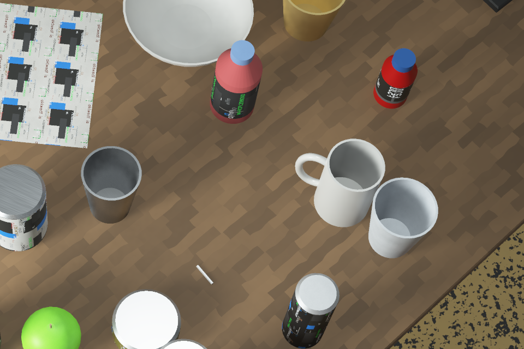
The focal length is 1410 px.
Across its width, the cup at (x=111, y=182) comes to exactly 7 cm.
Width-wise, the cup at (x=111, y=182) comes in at 7 cm.
